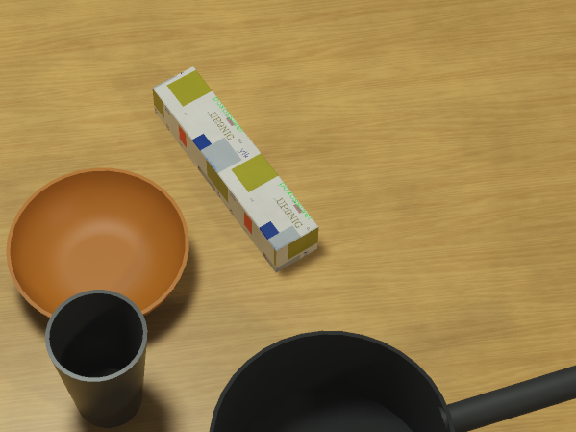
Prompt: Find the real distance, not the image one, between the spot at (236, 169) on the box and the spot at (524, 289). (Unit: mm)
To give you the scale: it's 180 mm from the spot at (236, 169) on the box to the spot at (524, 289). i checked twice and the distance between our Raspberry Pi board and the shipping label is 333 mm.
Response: 180

